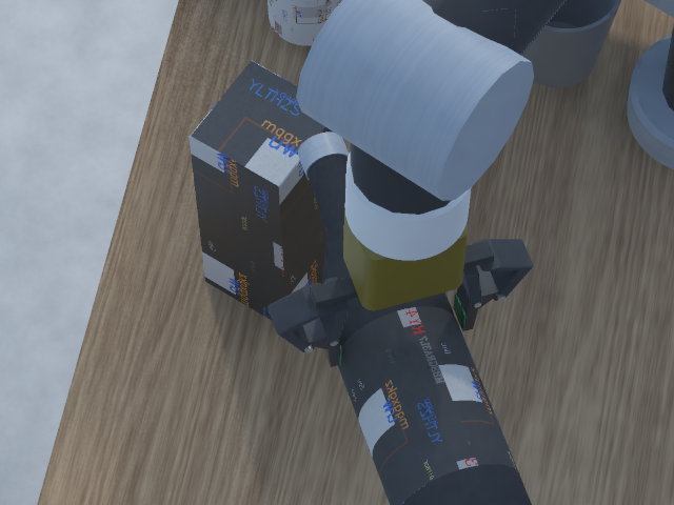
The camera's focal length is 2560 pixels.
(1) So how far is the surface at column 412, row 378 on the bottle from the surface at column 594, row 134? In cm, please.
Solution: 45cm
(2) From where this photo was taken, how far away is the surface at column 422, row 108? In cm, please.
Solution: 127cm
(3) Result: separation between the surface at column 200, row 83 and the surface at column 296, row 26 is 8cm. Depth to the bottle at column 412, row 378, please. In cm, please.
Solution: 142cm
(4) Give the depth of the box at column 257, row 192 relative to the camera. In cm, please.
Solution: 159cm
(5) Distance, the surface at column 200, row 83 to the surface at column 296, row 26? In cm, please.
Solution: 8cm
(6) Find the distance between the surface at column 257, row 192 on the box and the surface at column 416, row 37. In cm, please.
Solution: 37cm
